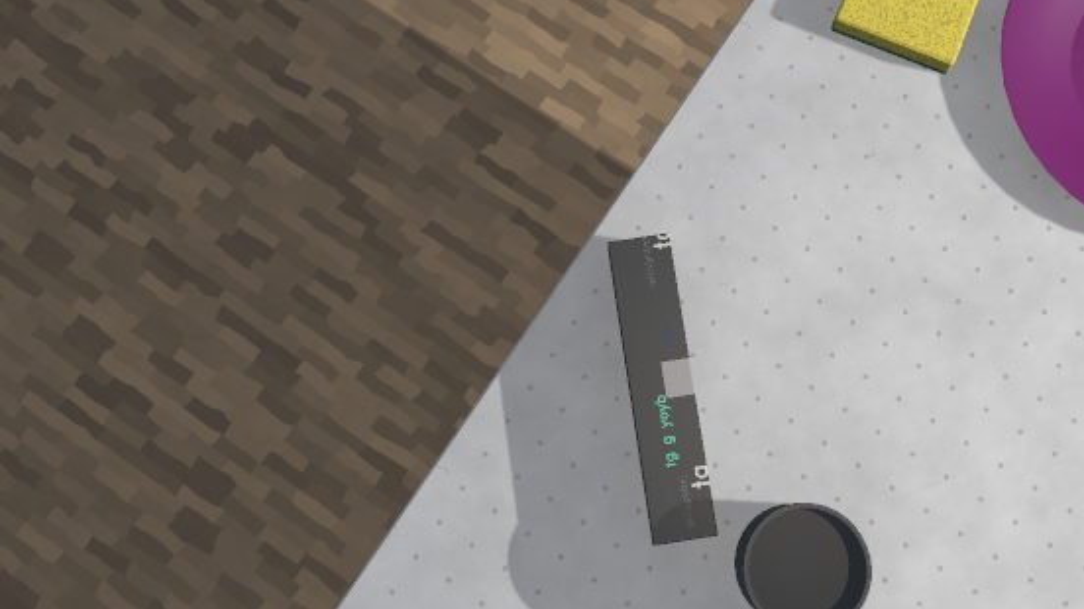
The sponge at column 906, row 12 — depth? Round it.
103 centimeters

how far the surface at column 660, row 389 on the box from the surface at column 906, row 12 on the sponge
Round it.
32 centimeters

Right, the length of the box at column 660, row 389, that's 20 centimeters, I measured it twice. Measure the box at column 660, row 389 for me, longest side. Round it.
20 centimeters

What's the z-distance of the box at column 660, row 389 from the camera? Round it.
95 centimeters

